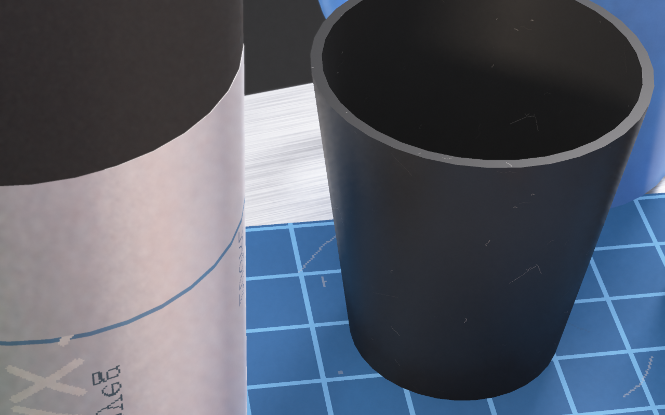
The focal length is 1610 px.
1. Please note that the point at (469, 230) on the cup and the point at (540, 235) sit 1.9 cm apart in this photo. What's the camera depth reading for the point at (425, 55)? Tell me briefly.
45.7 cm from the camera.
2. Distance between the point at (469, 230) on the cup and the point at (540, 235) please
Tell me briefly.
No need to estimate: it's 1.9 cm.
